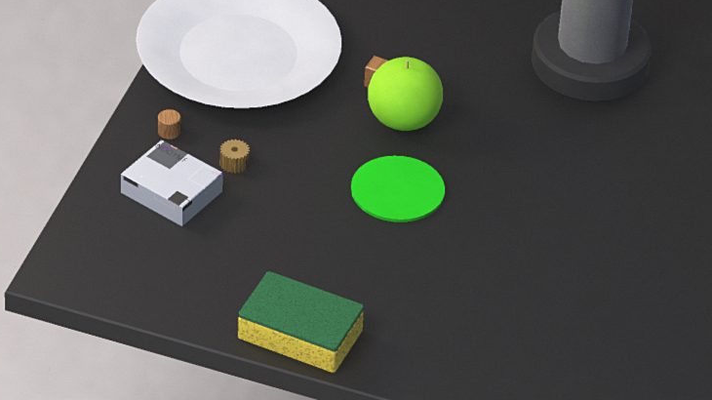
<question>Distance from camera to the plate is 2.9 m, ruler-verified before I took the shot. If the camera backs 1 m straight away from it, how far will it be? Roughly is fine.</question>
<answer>3.9 m</answer>
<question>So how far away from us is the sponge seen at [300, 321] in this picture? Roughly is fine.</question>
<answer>2.6 m</answer>
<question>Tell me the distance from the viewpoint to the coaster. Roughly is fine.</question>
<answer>2.8 m</answer>
